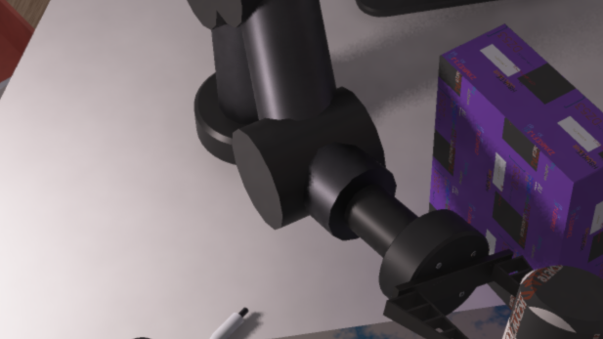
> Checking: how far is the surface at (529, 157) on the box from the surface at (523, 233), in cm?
8.3cm
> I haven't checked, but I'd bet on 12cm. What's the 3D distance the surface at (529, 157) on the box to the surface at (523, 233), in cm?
8.3cm
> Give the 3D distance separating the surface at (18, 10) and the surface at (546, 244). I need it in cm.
196cm
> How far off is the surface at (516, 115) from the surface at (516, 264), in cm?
11.2cm
